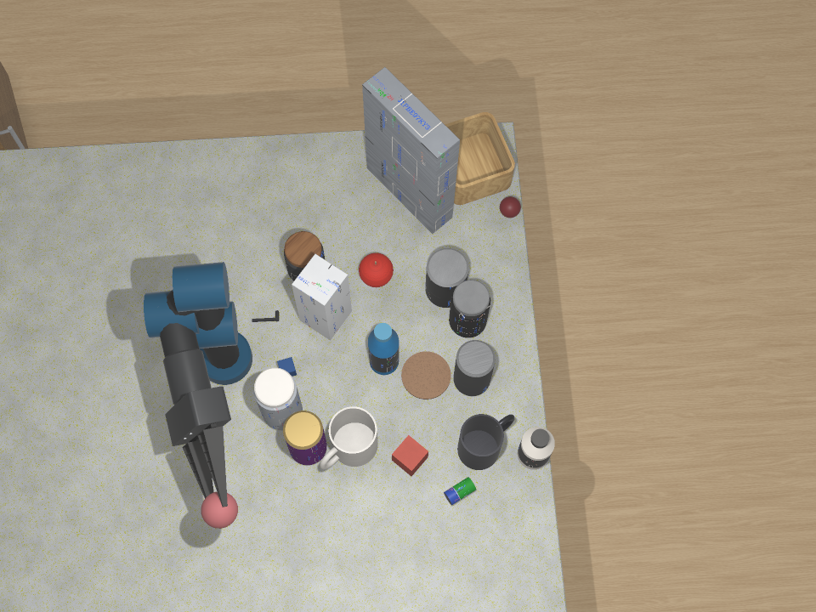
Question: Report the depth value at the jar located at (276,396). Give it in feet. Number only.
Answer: 6.4

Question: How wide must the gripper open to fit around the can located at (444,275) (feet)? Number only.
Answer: 0.2

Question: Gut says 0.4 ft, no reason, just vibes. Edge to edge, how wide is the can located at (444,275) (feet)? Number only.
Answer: 0.2

